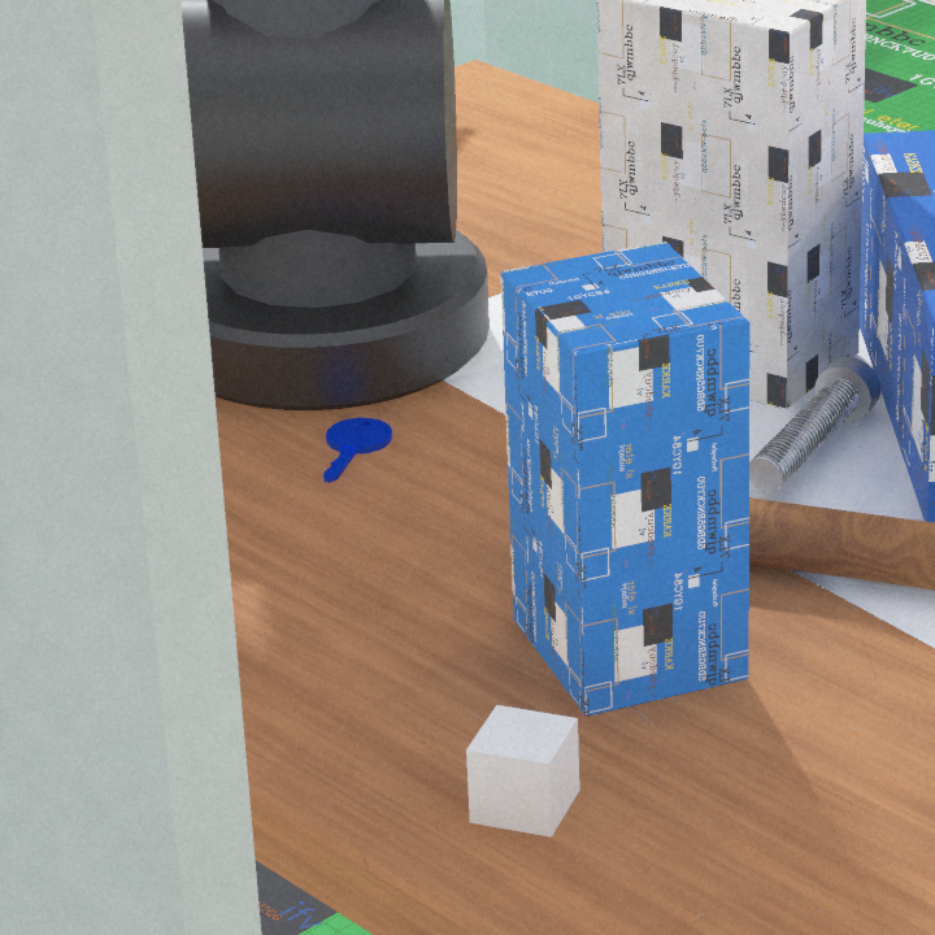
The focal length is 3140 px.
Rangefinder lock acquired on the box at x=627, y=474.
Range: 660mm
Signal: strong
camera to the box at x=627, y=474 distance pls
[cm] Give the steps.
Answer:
Depth = 66.0 cm (from the question)
No estimate is needed, so the answer is 66.0 cm.
